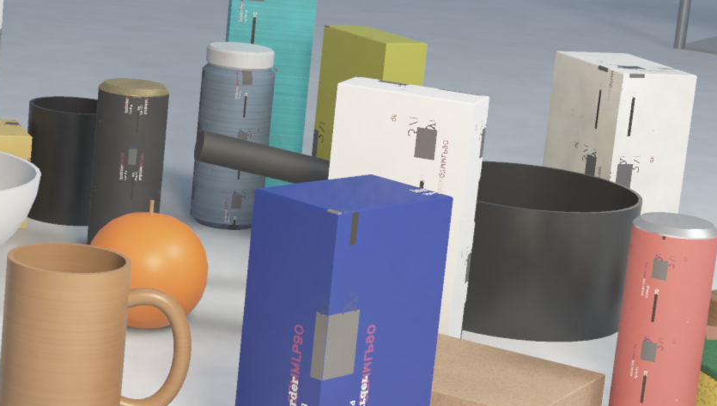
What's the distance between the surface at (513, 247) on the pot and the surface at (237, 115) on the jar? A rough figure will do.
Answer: 32 cm
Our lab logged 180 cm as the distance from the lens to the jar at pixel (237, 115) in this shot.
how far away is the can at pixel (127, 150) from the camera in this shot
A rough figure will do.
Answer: 165 cm
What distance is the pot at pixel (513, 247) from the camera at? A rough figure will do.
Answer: 156 cm
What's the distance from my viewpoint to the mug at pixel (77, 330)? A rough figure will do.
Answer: 119 cm
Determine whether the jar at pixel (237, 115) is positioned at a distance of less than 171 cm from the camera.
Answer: nope
